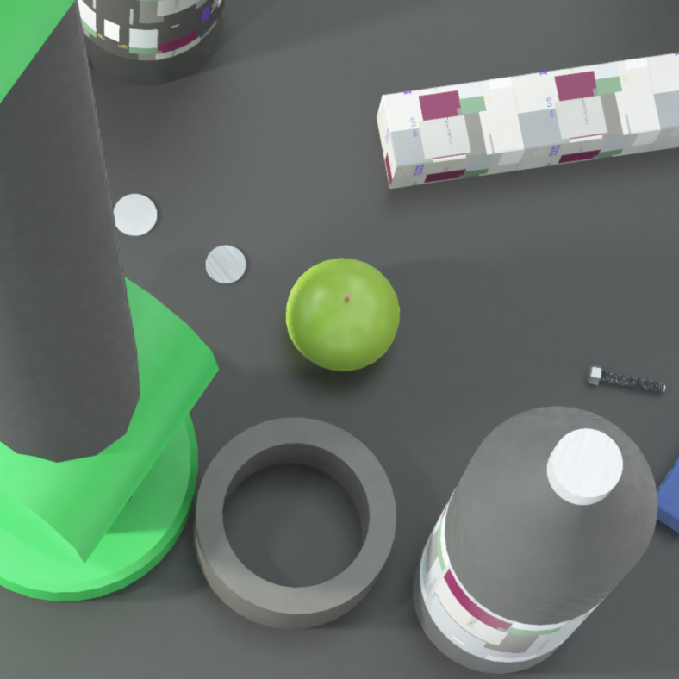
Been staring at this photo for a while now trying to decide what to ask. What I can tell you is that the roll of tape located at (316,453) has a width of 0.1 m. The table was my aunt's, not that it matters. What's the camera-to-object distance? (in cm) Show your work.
True size ≈ 10.0 cm (from the question)
Endpoints: (195, 509), (393, 537)
Size in the image = √((393 - 195)² + (537 - 509)²) = 200 px
Focal length ≈ 2940 px
Depth = focal length · true size / size in the image = 2940 · 10.0 / 200 = 147.0 cm
